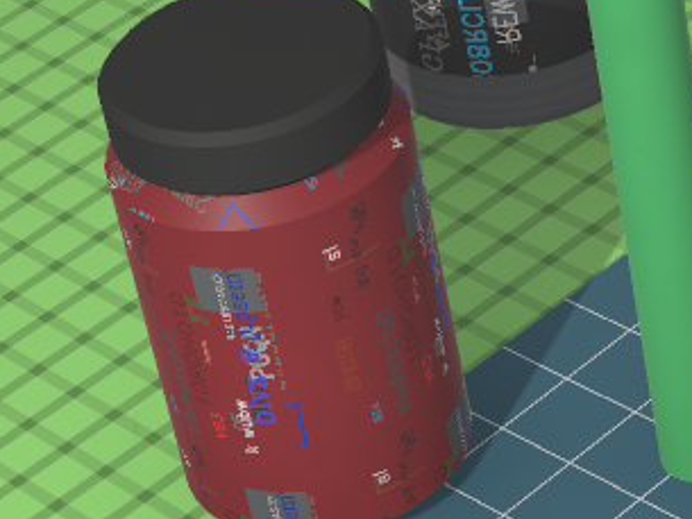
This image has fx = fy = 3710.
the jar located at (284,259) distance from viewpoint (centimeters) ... 71.1
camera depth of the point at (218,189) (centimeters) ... 70.5
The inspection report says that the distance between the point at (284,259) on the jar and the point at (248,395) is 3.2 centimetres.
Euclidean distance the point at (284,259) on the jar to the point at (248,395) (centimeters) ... 3.2
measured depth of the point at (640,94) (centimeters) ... 63.7
